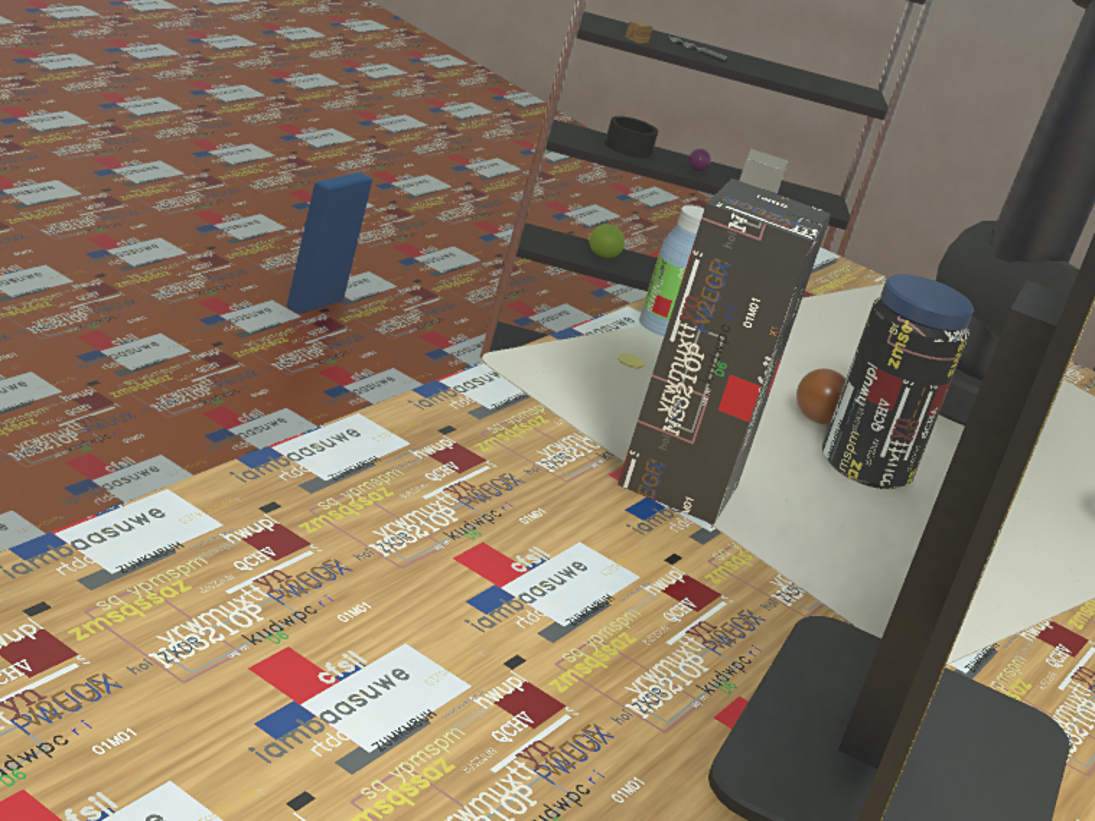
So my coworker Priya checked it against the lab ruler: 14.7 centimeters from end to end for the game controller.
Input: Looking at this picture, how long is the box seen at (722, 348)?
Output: 21.9 centimeters.
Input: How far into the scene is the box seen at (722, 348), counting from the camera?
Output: 116.8 centimeters.
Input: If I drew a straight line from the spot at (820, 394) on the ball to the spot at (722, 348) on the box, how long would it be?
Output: 23.4 centimeters.
